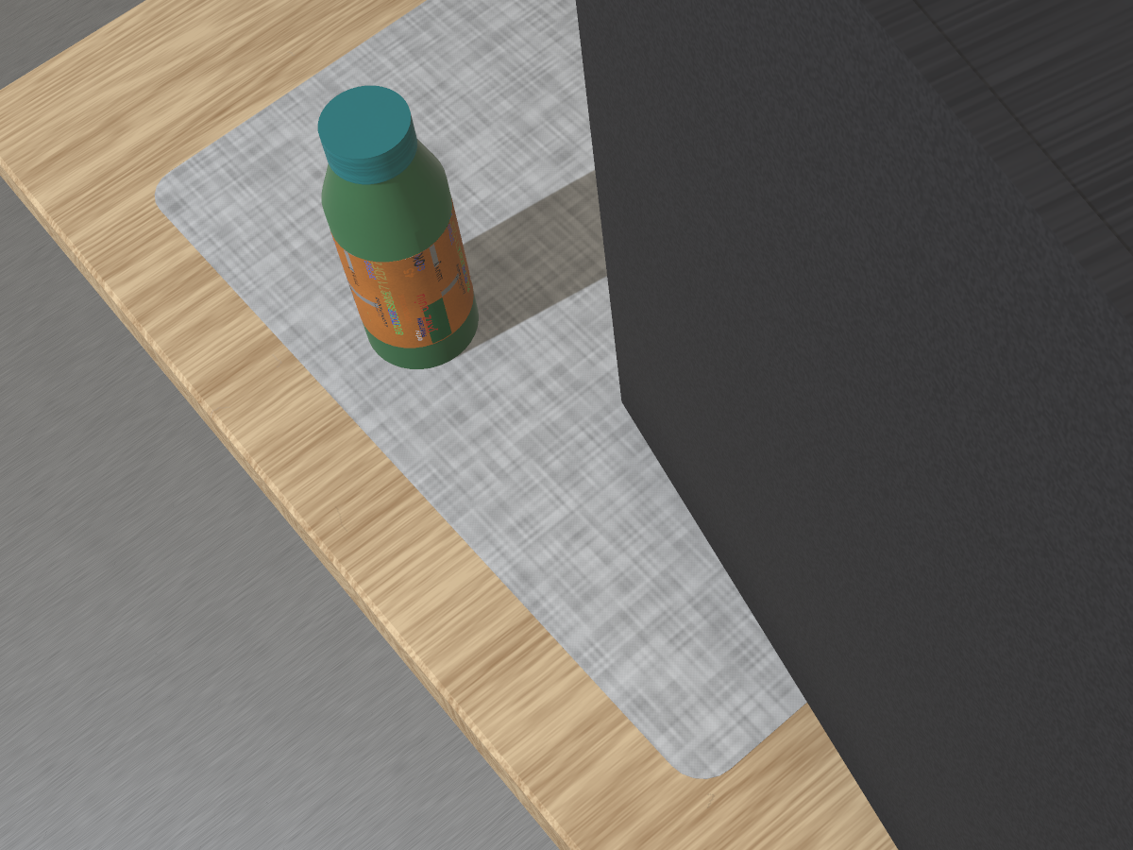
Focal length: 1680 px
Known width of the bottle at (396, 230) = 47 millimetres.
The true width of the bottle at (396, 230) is 47 millimetres.
